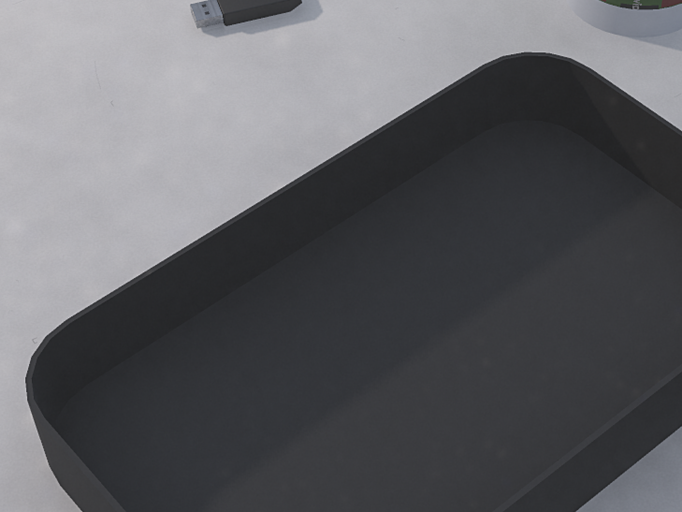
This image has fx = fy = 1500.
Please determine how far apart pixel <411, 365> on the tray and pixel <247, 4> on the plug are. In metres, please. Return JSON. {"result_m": 0.205}
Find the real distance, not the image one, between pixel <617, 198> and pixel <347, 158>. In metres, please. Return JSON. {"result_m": 0.107}
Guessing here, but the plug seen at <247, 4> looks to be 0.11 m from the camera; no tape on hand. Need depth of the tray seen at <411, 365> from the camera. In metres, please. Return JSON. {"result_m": 0.523}
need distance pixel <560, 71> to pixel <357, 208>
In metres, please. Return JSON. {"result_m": 0.095}
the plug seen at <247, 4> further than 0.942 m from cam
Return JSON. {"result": false}
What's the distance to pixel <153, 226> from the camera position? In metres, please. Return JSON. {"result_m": 0.576}
